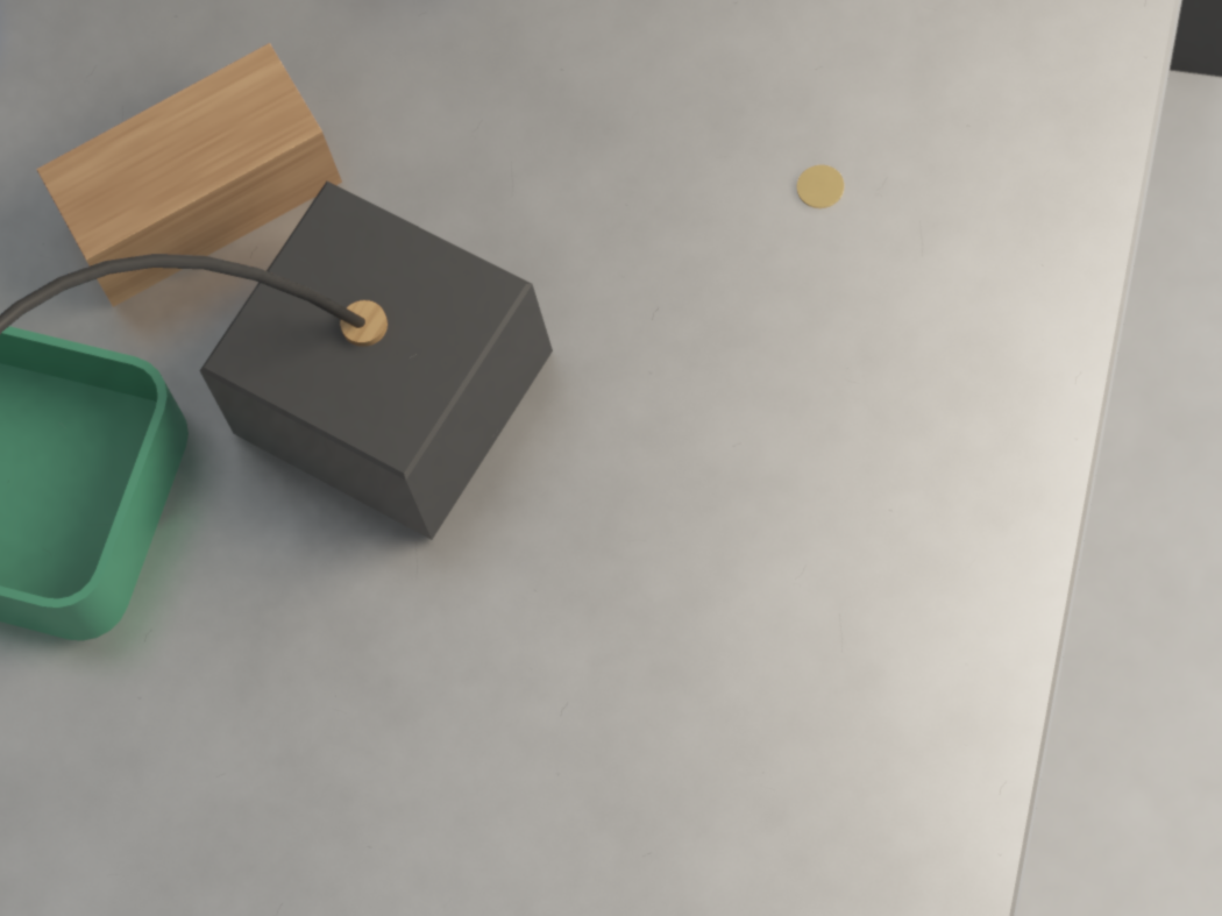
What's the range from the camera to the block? 1.74 meters
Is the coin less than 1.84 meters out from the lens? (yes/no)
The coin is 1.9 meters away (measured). no
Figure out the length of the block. 0.14 meters
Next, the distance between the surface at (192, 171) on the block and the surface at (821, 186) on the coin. 0.34 meters
